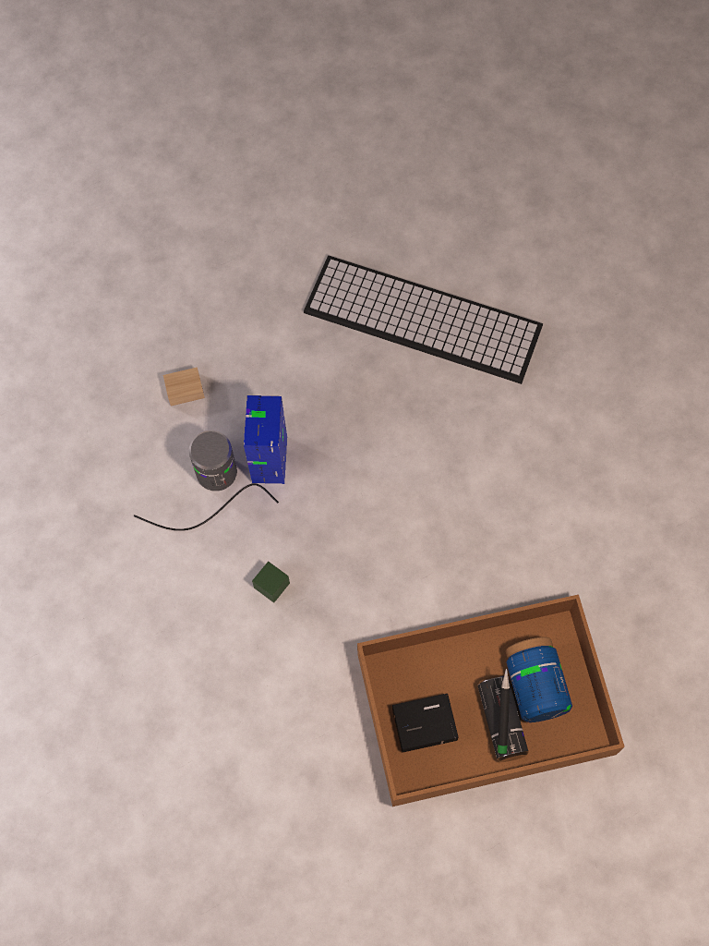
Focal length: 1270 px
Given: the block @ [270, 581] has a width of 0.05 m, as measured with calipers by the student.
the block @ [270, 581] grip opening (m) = 0.05
